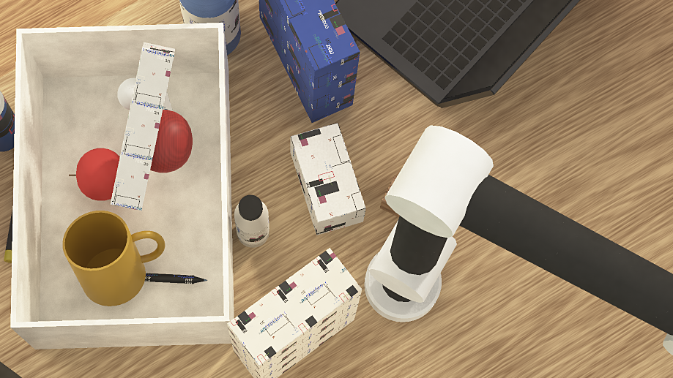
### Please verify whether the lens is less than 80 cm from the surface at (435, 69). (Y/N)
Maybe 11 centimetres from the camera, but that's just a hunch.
N.

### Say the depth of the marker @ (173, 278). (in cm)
187 cm.

